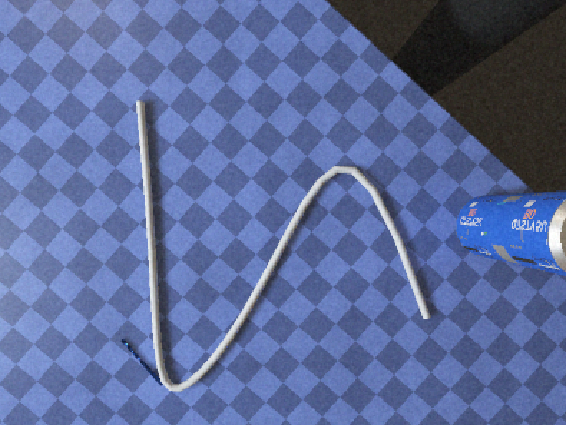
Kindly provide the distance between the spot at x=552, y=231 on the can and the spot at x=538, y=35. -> 136 centimetres.
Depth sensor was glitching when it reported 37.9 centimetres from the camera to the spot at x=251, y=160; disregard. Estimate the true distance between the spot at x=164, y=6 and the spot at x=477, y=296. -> 36.9 centimetres.
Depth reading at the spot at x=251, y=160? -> 37.4 centimetres.
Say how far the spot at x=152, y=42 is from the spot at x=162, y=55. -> 1.4 centimetres.
